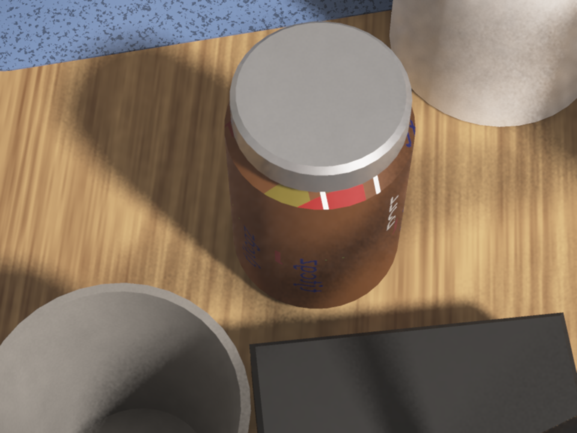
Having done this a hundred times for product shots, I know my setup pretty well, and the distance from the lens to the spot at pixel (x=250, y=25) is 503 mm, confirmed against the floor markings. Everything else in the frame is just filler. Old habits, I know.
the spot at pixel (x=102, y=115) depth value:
486 mm.
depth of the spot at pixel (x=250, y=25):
503 mm.
